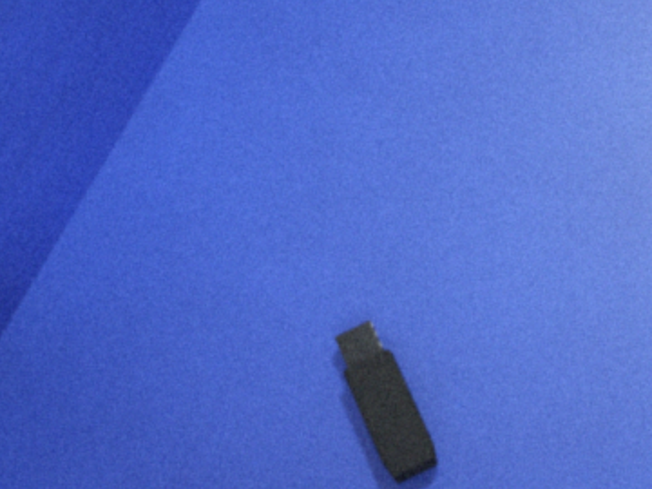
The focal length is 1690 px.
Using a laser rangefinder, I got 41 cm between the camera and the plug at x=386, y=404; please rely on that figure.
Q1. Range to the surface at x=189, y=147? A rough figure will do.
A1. Roughly 46 cm.

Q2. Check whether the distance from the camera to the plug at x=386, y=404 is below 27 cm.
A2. Nope.

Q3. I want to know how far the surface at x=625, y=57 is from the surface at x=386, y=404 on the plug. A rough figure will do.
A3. Roughly 11 cm.

